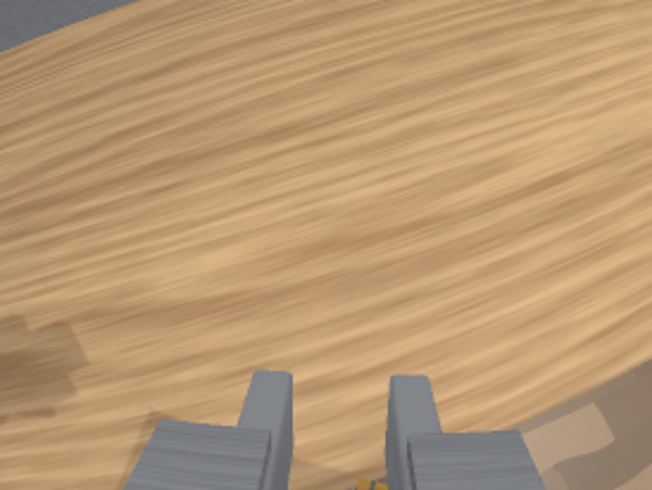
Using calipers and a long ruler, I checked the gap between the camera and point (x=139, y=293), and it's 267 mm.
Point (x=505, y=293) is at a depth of 239 mm.
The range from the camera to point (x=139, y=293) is 267 mm.
